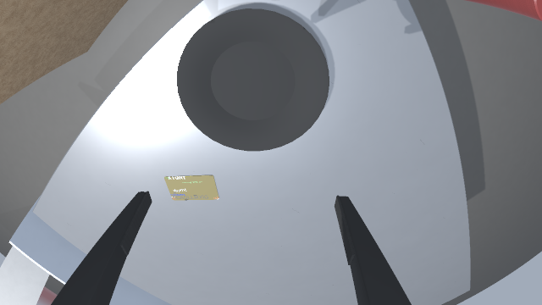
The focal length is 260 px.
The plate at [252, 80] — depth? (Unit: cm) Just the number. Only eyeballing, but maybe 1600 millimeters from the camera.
31.7

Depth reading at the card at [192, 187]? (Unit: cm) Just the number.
42.2

